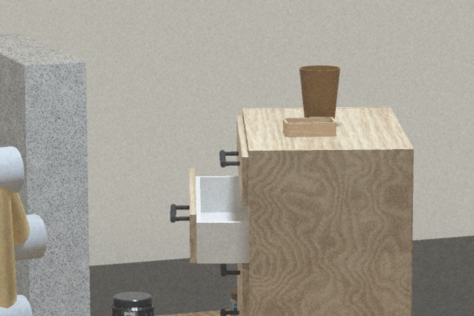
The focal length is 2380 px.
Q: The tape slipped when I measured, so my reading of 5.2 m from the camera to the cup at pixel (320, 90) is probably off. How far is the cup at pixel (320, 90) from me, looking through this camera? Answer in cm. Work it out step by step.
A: True span ≈ 6.5 cm
Endpoints: (302, 90), (337, 92)
Span in pixels = sqrt((337 - 302)^2 + (92 - 90)^2) = 35 px
Distance from the camera = focal length * true span / span in pixels = 2380 * 6.5 / 35 = 442.0 cm
